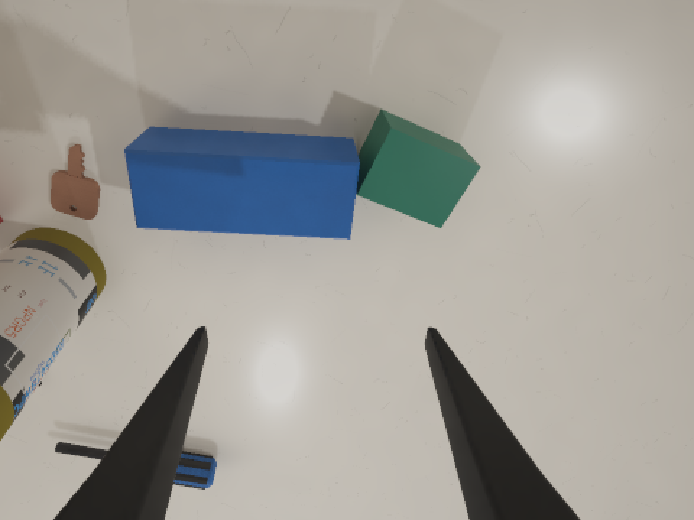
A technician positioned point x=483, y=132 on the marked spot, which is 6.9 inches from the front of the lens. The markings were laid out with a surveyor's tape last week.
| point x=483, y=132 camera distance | 6.9 inches |
